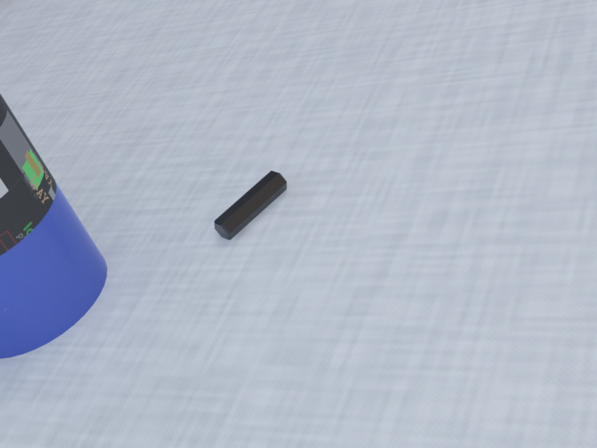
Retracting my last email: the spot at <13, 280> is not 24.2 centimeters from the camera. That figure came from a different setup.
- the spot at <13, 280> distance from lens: 33.8 centimeters
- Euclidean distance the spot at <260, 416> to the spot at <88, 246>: 11.2 centimeters
